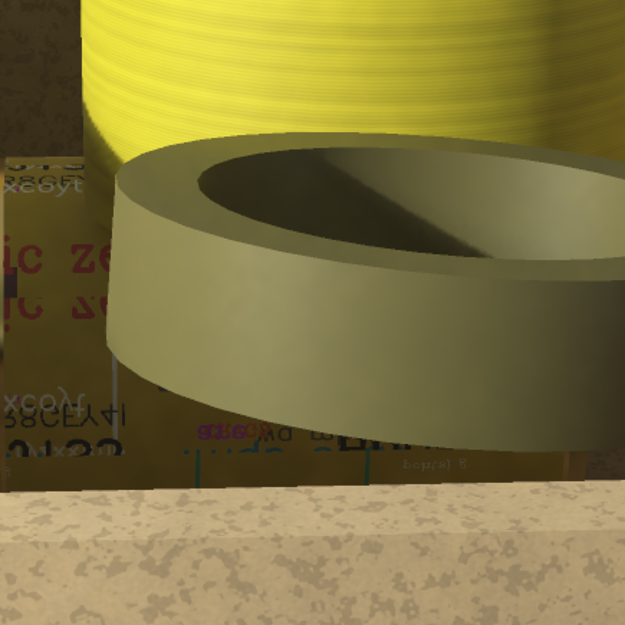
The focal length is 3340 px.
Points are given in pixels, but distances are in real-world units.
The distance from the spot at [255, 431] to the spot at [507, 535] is 209 mm.
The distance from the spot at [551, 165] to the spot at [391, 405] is 89 mm.
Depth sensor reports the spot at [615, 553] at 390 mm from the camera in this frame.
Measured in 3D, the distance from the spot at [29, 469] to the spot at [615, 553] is 221 mm.
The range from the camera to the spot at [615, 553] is 390 mm.
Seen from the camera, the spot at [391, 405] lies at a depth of 452 mm.
